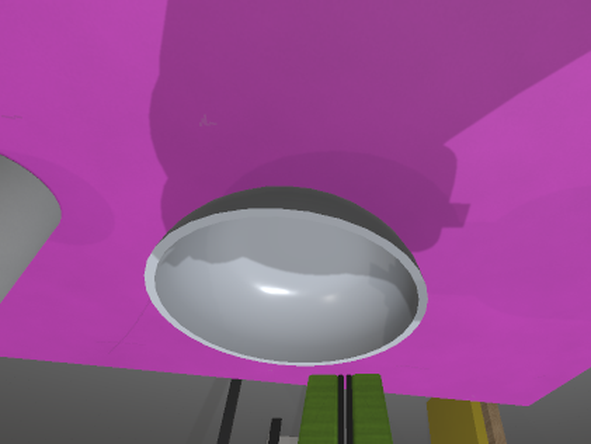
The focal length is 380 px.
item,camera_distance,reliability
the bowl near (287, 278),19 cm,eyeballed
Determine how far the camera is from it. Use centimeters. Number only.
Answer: 16.9
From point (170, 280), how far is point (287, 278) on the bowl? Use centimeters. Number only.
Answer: 4.8
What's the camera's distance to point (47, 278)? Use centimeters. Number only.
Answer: 19.5
